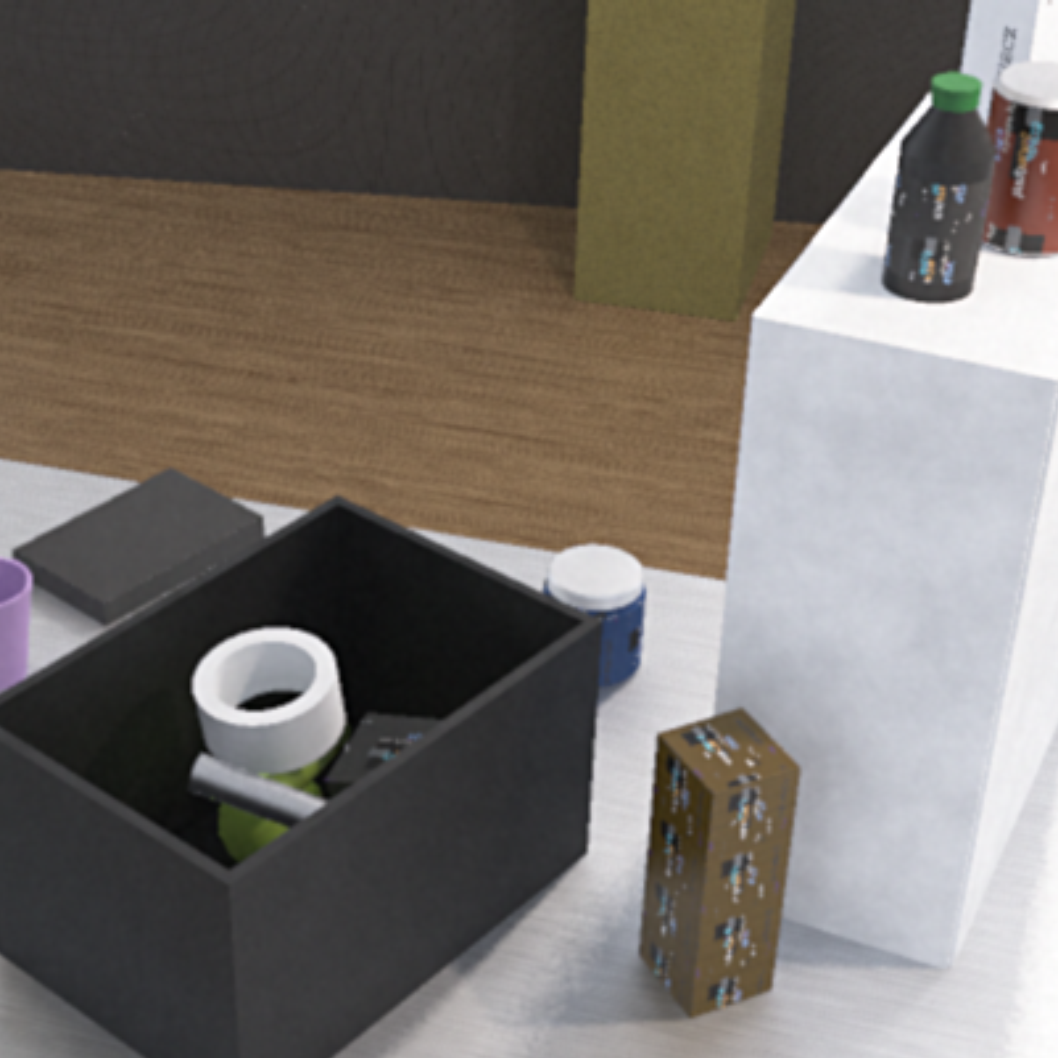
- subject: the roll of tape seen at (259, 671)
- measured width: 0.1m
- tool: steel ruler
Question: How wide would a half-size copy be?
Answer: Going by the figure you gave, it's 0.05m.

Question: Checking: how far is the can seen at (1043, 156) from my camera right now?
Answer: The depth is 1.47m.

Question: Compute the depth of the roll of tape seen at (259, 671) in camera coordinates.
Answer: The camera is 1.68m from the roll of tape seen at (259, 671).

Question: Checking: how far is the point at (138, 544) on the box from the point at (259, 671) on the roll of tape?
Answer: Straight line: 0.46m.

